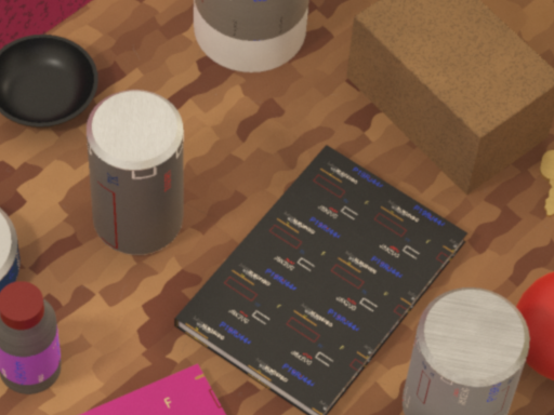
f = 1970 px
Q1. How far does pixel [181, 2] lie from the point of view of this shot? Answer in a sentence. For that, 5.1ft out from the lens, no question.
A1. The depth is 5.1ft.

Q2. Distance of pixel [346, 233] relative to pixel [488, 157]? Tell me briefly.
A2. Straight line: 0.4ft.

